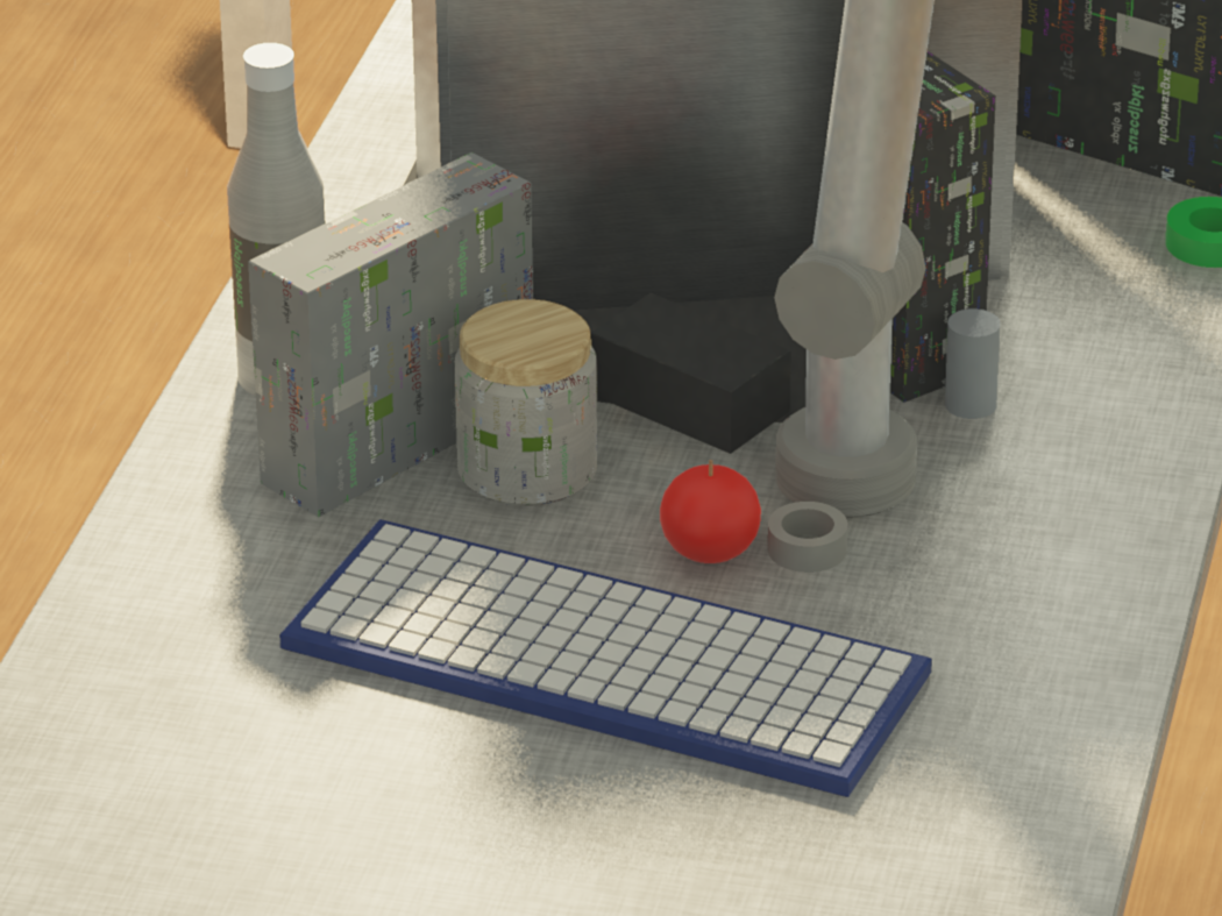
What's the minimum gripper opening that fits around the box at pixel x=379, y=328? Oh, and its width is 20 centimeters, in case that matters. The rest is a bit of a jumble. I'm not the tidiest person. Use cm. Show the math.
Actual size ≈ 20.0 cm (from the question)
There's nothing to calculate: the width is 20.0 cm.
